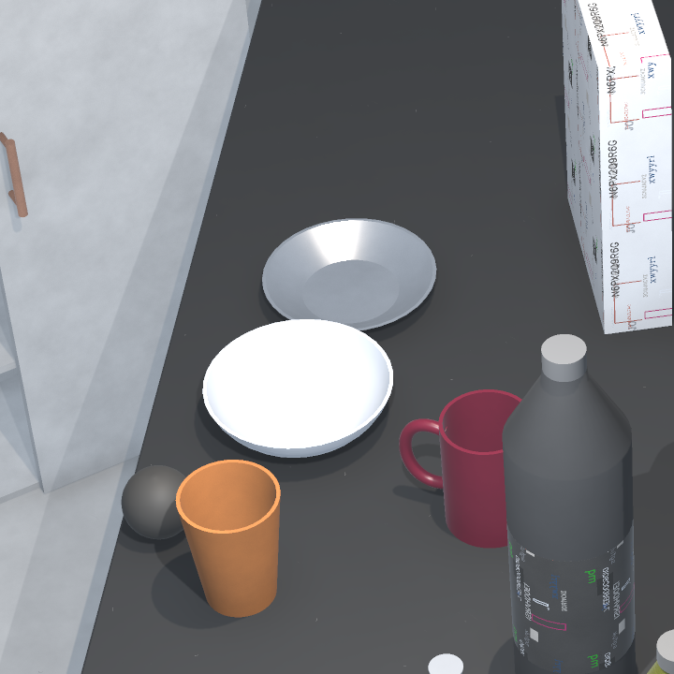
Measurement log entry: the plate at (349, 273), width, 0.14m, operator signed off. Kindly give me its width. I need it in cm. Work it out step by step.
Physical size = 14.0 cm (your figure)
There's nothing to calculate: the width is 14.0 cm.
